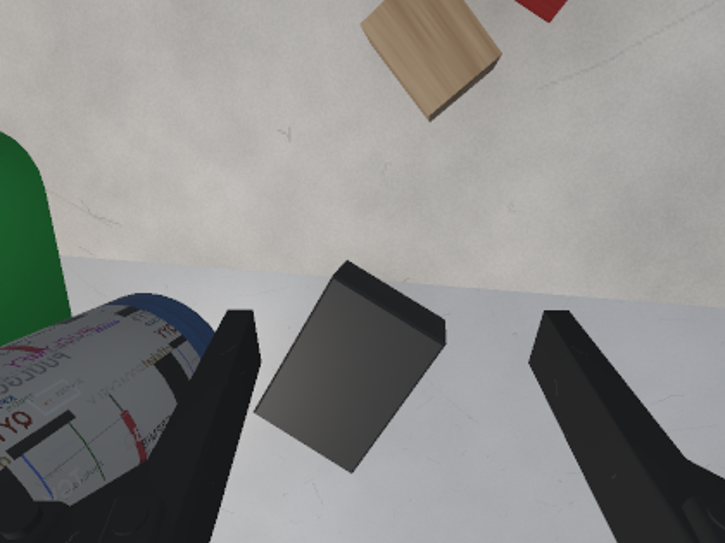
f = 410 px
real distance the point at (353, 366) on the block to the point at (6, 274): 12cm
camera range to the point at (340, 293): 12cm
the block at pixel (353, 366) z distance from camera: 13cm
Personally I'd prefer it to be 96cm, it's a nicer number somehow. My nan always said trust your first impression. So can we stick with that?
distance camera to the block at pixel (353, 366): 13cm
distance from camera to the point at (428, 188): 13cm
